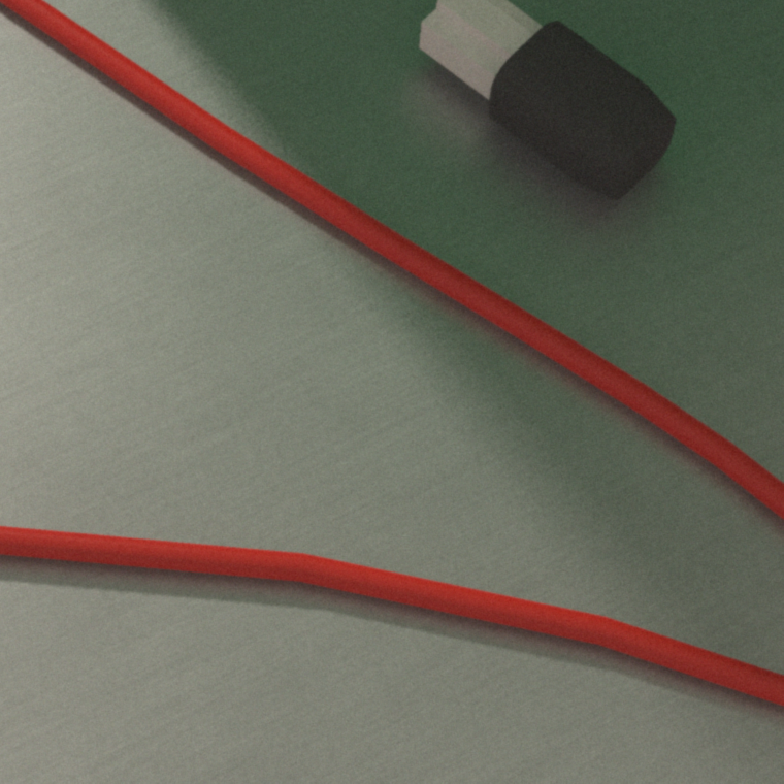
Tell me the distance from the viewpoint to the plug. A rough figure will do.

Roughly 43 centimeters.

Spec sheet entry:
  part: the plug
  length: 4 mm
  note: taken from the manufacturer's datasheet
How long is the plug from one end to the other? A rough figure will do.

I think there's been a mix-up: it looks like 4 centimeters, not 4 mm.

